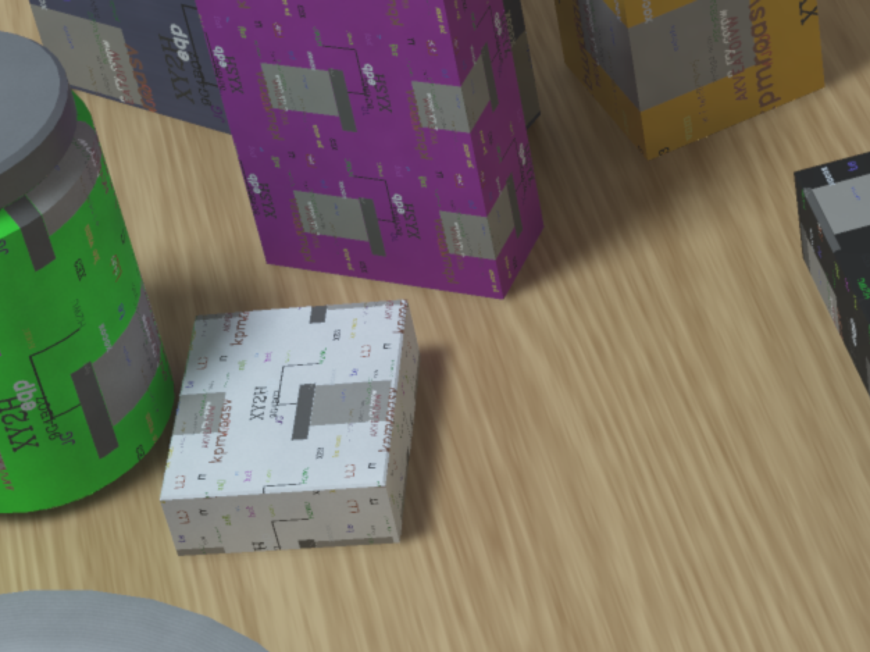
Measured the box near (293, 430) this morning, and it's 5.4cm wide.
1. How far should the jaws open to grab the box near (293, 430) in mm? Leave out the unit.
54
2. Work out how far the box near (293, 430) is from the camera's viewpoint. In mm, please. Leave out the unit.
644
